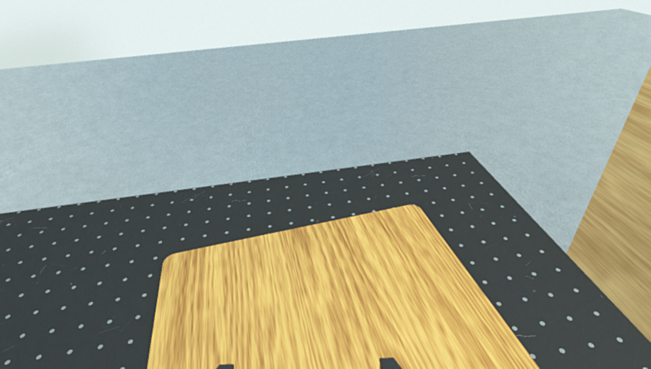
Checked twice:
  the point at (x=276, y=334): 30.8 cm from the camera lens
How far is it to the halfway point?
Going by the figure you gave, it's 15.4 cm.

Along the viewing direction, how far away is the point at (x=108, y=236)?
The camera is 42.4 cm from the point at (x=108, y=236).

